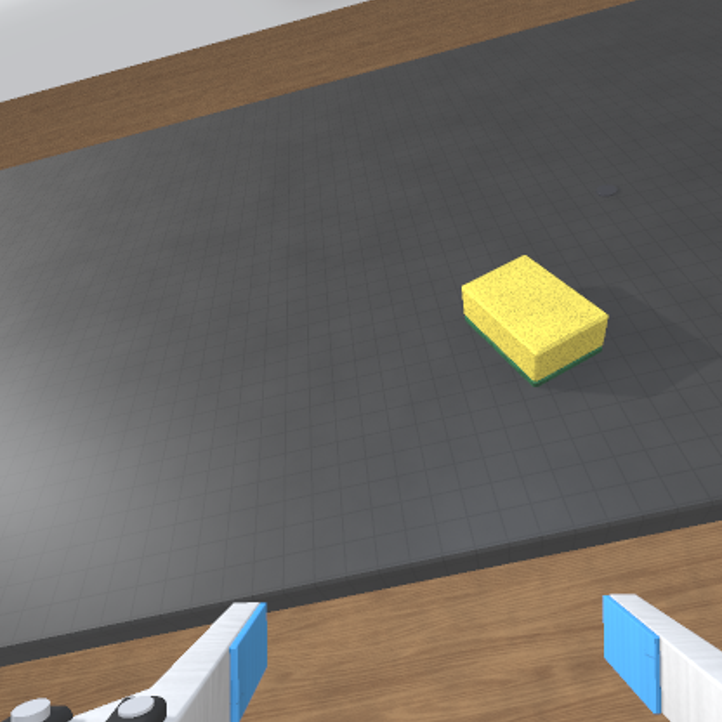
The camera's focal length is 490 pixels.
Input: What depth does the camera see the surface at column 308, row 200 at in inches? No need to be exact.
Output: ~24 in.
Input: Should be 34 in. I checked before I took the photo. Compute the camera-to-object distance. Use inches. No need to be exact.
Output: 34 in.
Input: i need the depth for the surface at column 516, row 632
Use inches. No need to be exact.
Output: ~44 in.
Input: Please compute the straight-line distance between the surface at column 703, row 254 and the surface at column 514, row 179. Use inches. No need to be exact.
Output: ~12 in.
